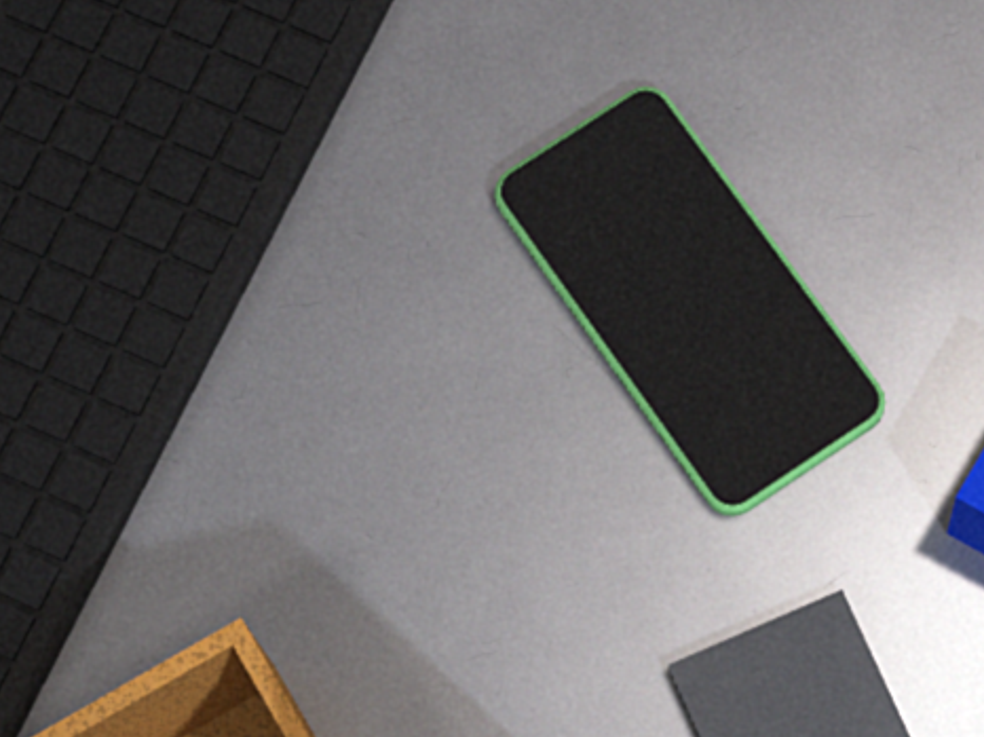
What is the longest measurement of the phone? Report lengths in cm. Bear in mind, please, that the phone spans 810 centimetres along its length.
That 810 centimetres doesn't fit this picture. I'd estimate 15 centimetres.

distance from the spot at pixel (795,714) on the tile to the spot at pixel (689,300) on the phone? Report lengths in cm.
15.3 centimetres

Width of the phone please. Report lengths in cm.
7.2 centimetres

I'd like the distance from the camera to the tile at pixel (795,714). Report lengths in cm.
107.5 centimetres

